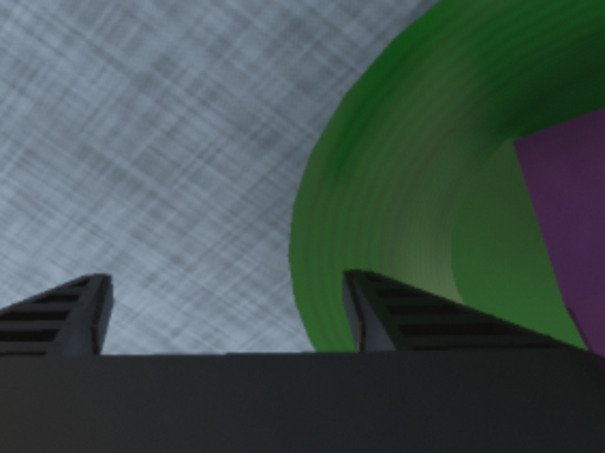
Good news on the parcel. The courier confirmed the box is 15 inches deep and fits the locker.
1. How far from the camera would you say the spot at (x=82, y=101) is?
7.1 inches
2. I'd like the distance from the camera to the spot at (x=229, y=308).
8.9 inches
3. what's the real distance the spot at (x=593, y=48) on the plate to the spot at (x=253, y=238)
3.9 inches
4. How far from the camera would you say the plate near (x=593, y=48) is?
6.1 inches
